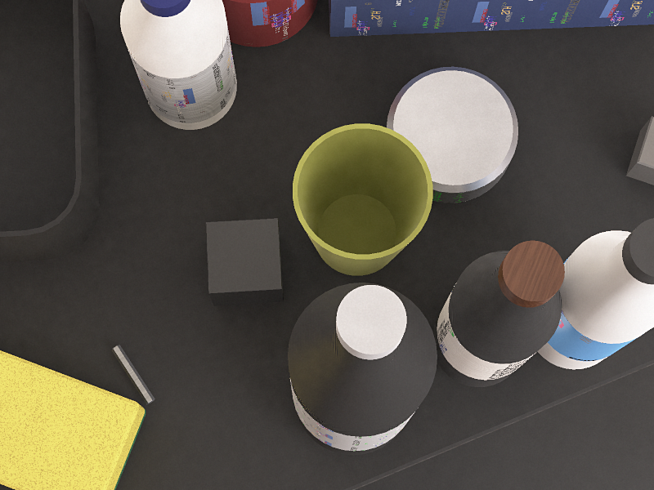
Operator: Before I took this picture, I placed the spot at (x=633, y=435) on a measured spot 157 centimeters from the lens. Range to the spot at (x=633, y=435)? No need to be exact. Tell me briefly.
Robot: It's 157 centimeters away.
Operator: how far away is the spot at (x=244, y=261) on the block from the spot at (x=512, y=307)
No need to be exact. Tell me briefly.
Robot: Straight line: 20 centimeters.
